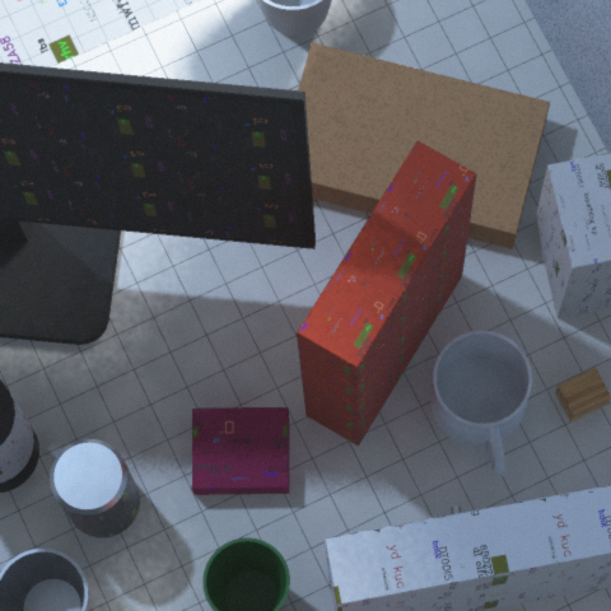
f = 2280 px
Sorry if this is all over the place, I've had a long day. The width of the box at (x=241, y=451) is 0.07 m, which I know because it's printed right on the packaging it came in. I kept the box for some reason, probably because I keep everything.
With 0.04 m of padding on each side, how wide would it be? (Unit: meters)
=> 0.15
